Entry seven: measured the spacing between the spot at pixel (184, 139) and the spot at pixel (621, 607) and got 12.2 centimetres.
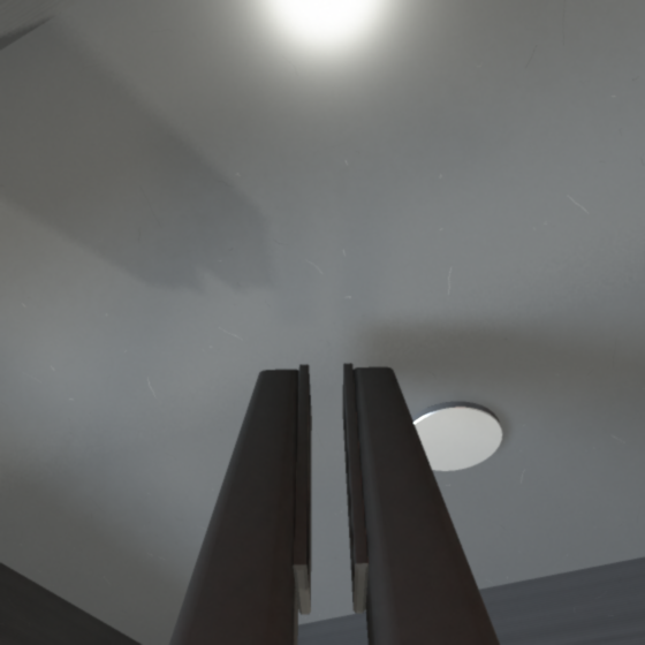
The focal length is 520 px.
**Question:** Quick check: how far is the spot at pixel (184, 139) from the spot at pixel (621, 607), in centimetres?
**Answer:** 12.2 cm

